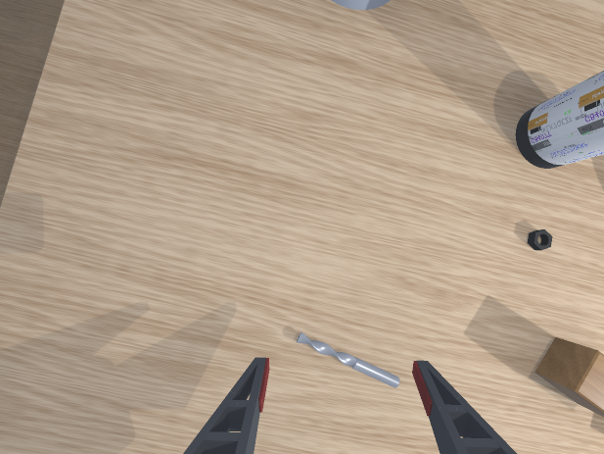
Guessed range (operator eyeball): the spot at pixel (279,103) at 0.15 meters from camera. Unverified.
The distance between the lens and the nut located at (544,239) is 0.31 meters.
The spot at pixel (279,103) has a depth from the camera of 0.29 meters.
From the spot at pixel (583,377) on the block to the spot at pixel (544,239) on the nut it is 0.11 meters.
